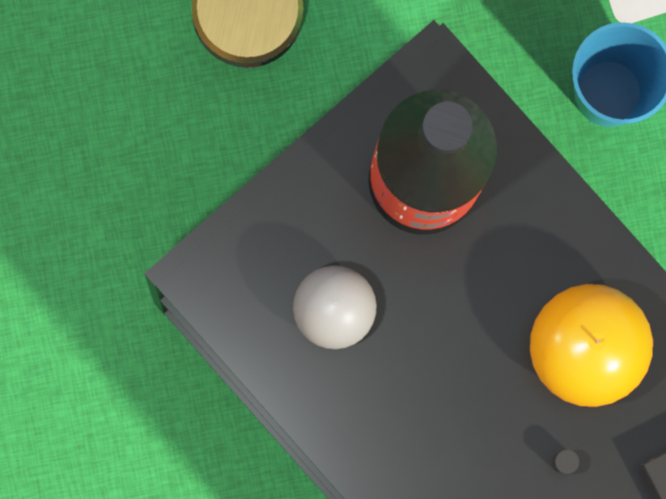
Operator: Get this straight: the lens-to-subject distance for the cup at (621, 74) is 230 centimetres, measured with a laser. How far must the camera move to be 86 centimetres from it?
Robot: 144 centimetres
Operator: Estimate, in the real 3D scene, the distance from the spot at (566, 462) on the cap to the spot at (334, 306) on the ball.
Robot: 16 centimetres
